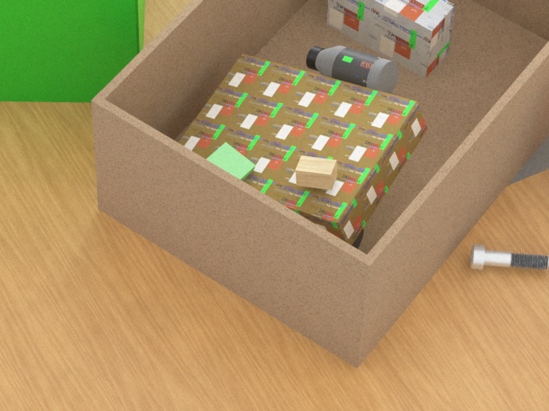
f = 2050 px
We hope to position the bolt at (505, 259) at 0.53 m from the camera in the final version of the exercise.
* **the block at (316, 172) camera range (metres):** 2.44
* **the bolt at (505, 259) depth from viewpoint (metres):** 2.56
